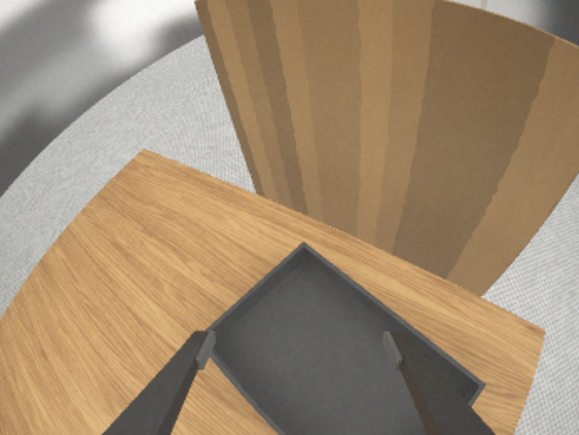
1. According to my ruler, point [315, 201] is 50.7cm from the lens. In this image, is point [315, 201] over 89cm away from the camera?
no
